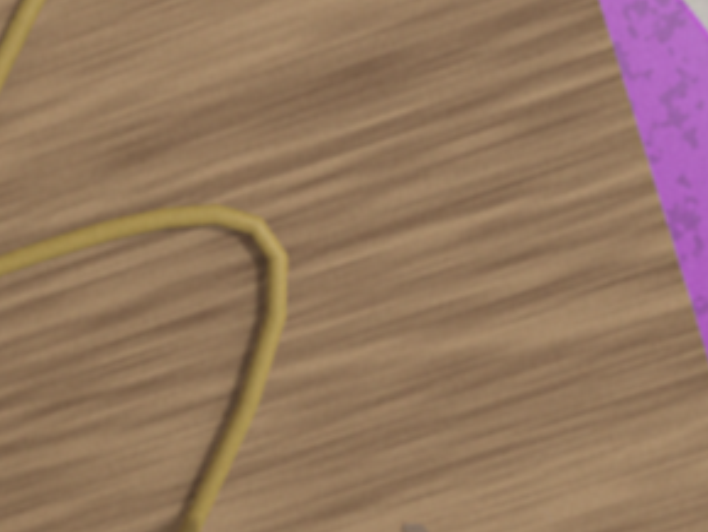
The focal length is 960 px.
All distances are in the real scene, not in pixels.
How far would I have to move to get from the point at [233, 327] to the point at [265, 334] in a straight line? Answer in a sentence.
The direct distance between the point at [233, 327] and the point at [265, 334] works out to 0.8 cm.

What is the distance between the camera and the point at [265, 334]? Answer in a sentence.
The point at [265, 334] has a depth from the camera of 21.5 cm.

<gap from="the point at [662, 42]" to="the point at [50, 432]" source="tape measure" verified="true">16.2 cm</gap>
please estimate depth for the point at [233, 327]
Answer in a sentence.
The point at [233, 327] is at a depth of 21.8 cm.

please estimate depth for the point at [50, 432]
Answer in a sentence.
The point at [50, 432] has a depth from the camera of 21.7 cm.

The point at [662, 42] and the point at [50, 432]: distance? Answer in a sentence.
A string stretched from the point at [662, 42] to the point at [50, 432] would measure 16.2 cm.

